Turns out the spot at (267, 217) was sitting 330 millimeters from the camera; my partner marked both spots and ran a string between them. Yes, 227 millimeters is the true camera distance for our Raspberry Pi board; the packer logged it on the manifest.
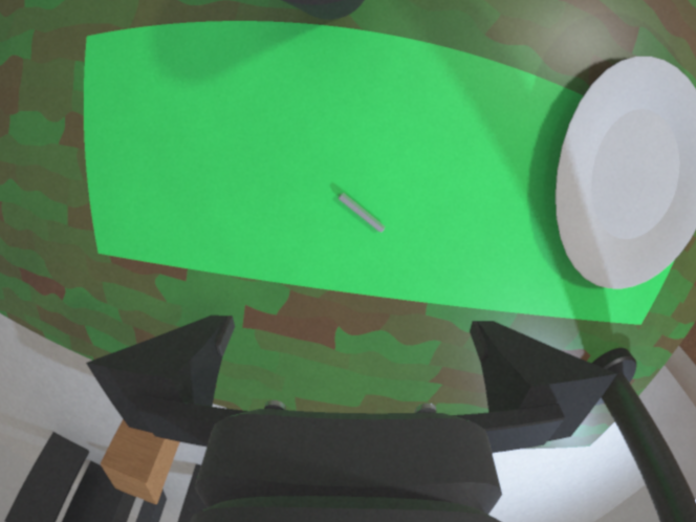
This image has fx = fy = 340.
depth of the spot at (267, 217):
330 millimeters.
